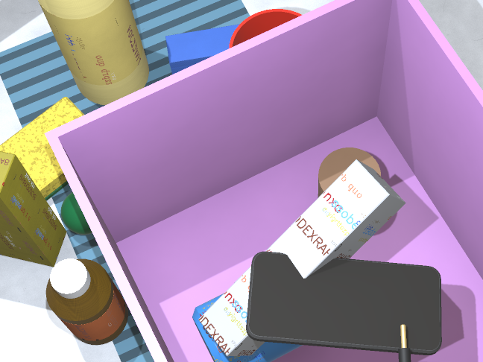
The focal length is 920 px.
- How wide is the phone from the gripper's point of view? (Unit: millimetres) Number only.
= 71
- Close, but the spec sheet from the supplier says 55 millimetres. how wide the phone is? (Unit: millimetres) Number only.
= 55
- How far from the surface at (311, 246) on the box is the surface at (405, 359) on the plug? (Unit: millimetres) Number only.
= 85
